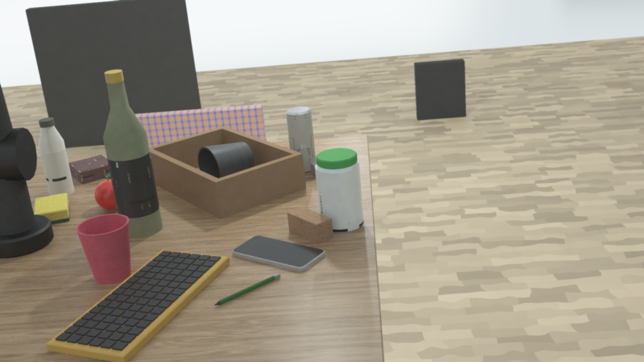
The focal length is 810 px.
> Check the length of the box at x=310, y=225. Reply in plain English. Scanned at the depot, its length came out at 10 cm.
10 cm.
